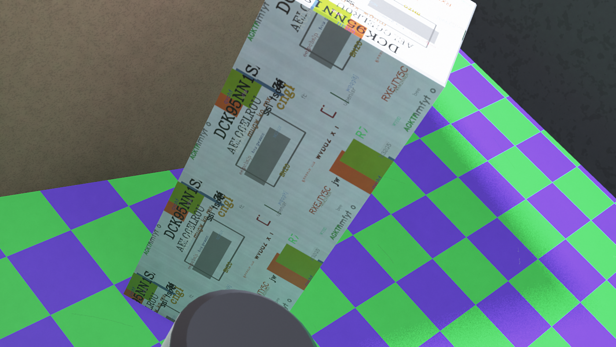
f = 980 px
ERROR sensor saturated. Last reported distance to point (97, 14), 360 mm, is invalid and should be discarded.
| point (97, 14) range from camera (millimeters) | 417 |
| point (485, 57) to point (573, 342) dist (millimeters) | 302 |
